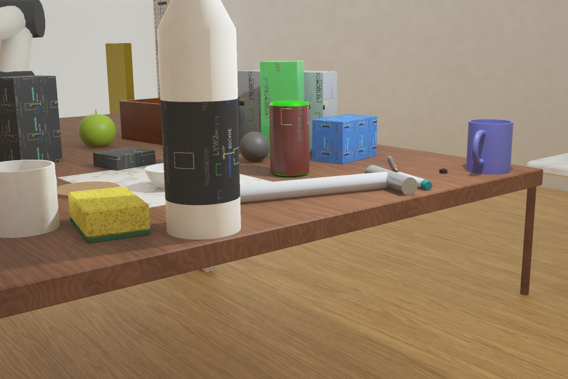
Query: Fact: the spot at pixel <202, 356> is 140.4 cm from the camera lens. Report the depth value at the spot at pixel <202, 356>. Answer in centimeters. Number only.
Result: 140.4
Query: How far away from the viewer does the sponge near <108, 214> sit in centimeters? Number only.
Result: 56.3
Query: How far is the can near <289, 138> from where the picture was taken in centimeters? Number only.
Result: 81.5
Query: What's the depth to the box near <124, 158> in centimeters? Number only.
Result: 88.9
